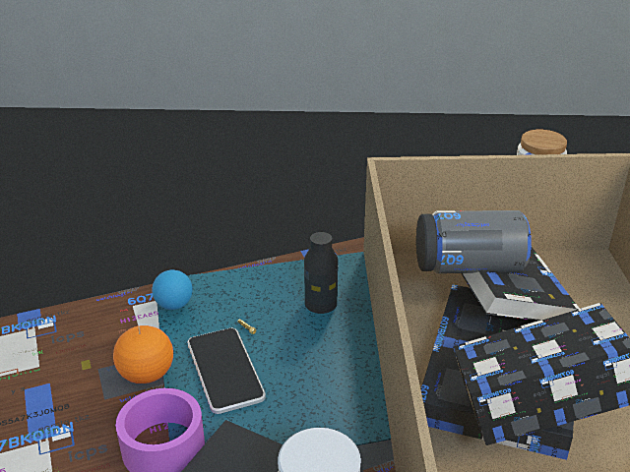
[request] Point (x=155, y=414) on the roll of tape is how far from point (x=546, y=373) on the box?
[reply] 17.7 inches
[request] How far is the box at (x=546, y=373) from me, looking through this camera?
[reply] 30.3 inches
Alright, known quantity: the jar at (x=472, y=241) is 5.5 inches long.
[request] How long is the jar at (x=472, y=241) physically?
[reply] 5.5 inches
